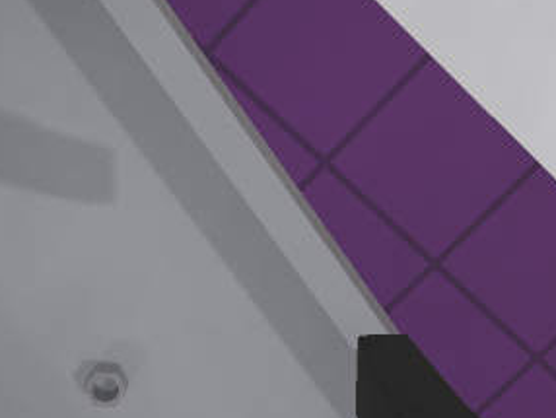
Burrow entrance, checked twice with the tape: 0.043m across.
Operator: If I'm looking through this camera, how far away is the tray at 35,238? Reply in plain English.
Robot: The tray at 35,238 is at a depth of 0.169m.
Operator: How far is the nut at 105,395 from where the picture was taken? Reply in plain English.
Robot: Measured from the camera, the nut at 105,395 is 0.181m away.
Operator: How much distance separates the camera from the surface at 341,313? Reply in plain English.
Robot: The camera sees the surface at 341,313 at a depth of 0.142m.
